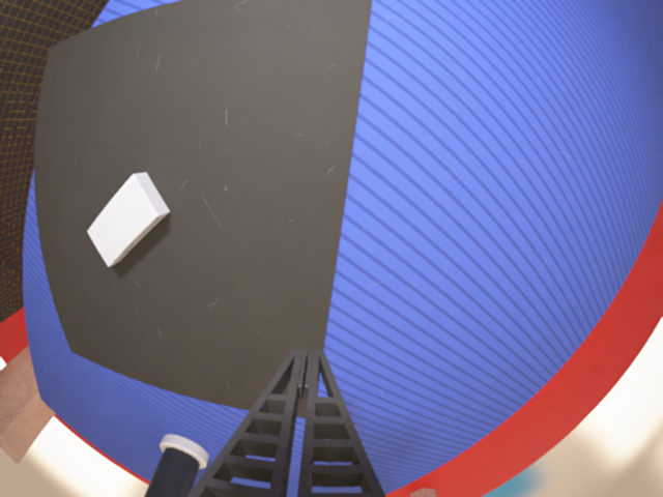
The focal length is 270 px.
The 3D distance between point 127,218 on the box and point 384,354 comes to 290 mm.
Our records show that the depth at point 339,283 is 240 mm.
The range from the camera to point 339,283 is 240 mm.
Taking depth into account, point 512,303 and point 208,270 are 320 mm apart.
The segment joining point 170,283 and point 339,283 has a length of 167 mm.
